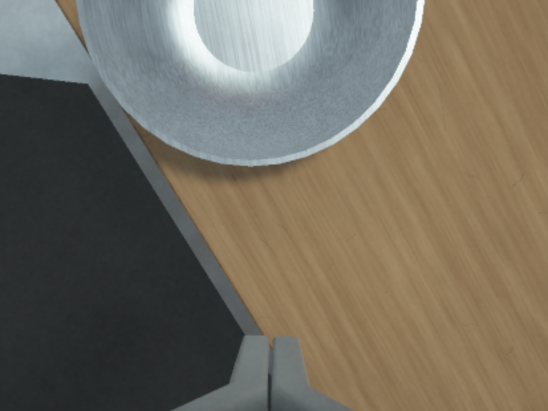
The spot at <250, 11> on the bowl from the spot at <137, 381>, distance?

Approx. 59.7 cm

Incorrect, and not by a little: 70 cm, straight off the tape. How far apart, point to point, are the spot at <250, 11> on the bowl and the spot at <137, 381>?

70 cm

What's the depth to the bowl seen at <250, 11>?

Approx. 33.5 cm

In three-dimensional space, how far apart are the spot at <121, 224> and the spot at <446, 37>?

Approx. 92.2 cm

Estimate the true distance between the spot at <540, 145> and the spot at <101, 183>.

Approx. 97.6 cm

